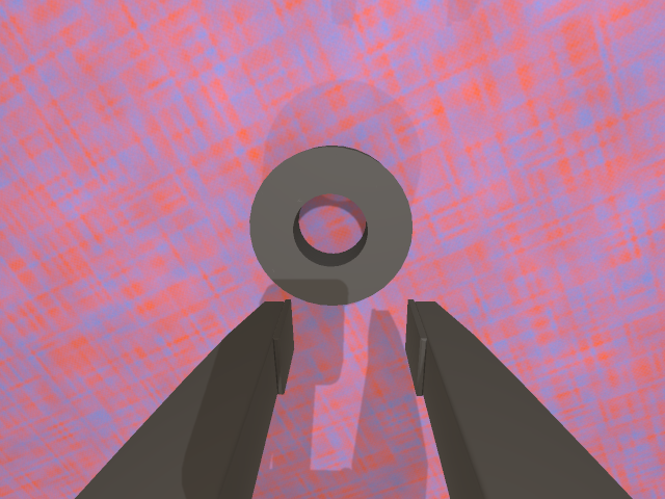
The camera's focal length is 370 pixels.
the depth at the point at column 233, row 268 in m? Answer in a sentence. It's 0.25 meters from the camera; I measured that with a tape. The camera sees the point at column 233, row 268 at a depth of 0.25 meters.
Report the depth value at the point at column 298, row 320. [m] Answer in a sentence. The point at column 298, row 320 is at a depth of 0.259 meters.
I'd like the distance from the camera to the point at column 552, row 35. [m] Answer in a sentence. Seen from the camera, the point at column 552, row 35 lies at a depth of 0.202 meters.
